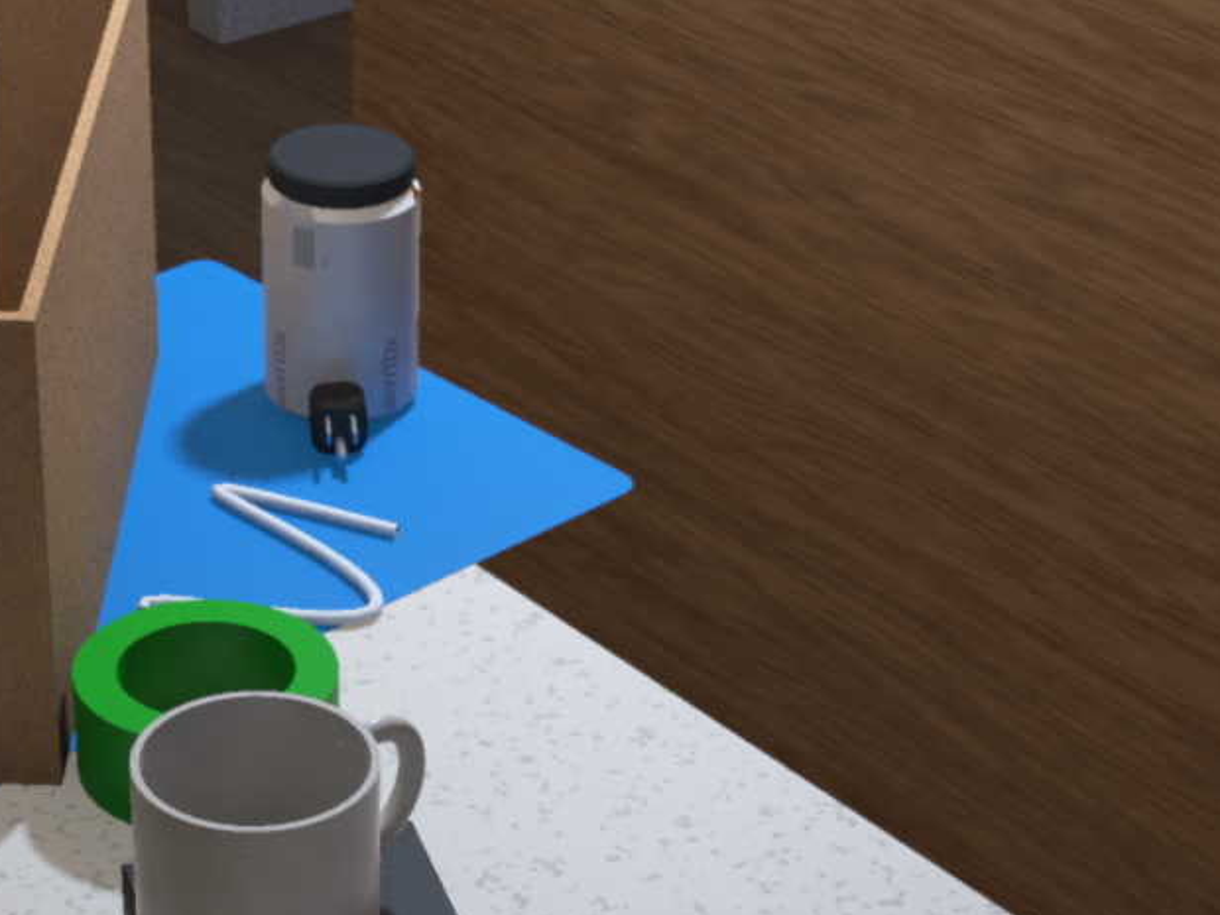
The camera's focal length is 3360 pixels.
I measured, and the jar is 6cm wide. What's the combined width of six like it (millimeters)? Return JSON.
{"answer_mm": 360}

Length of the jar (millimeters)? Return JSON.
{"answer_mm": 100}

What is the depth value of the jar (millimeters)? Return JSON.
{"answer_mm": 1301}

